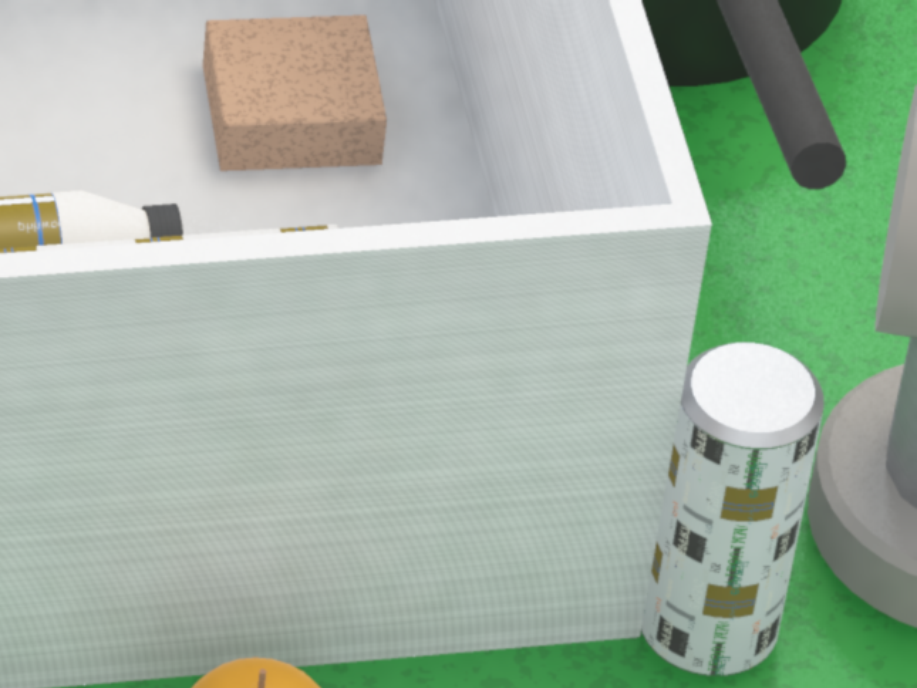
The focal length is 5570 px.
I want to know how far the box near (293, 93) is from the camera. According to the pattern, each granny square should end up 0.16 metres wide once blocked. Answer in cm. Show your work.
Actual size: about 7.0 cm
Edges: (208, 96), (379, 89)
Size in the image = sqrt((379 - 208)^2 + (96 - 89)^2) = 171 px
Distance = focal length * actual size / size in the image = 5570 * 7.0 / 171 = 228.0 cm
